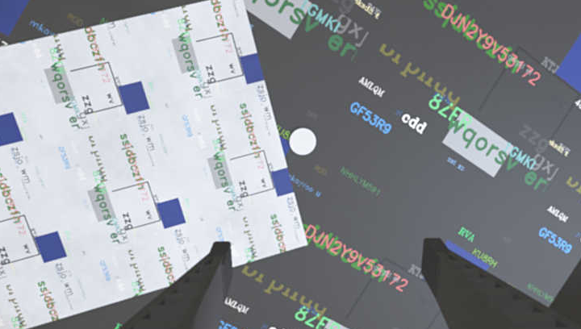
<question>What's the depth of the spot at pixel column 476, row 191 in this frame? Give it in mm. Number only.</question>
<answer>356</answer>
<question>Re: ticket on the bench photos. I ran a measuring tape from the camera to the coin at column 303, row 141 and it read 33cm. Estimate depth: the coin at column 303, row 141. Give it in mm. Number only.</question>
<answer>330</answer>
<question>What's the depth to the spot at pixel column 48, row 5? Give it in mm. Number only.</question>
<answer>296</answer>
